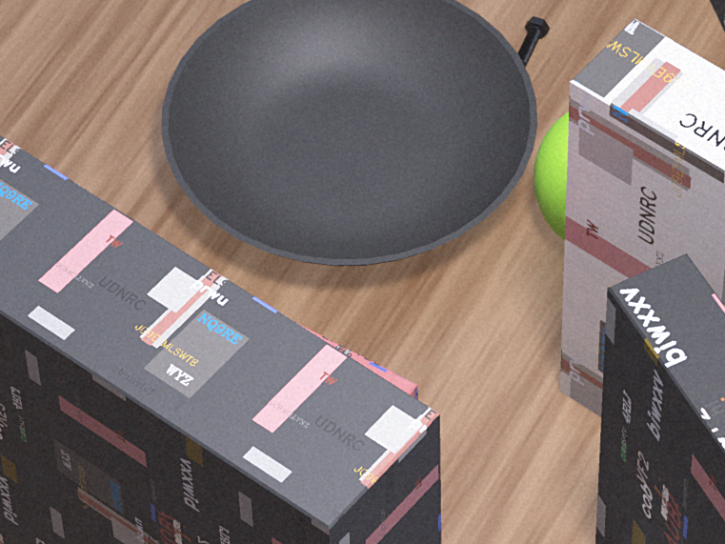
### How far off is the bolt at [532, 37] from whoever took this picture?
1.61 meters.

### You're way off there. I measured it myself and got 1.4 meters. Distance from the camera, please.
1.4 meters.

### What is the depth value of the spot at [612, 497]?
1.22 meters.

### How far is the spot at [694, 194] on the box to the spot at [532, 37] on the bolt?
0.24 meters.

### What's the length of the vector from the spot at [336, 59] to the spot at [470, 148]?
0.07 meters.

